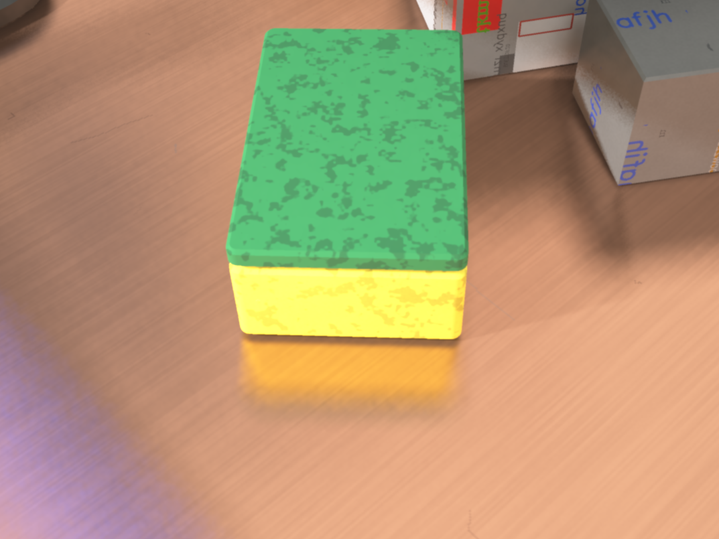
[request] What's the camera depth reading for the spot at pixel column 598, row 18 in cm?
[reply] Approx. 28.4 centimeters
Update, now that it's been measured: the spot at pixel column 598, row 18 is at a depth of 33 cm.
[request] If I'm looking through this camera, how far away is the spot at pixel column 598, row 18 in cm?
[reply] 33 centimeters
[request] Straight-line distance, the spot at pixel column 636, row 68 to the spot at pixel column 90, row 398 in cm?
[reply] Approx. 19.2 centimeters
